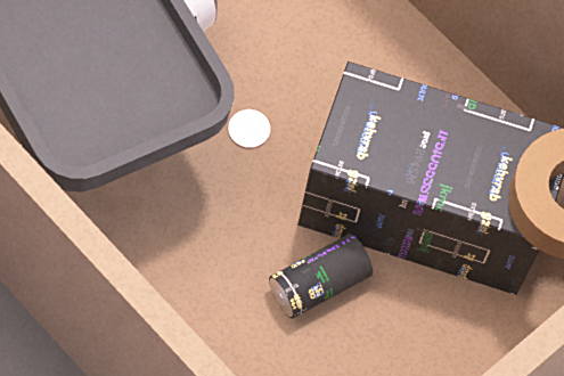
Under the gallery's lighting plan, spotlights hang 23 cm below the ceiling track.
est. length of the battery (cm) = 5.5
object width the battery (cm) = 2.5
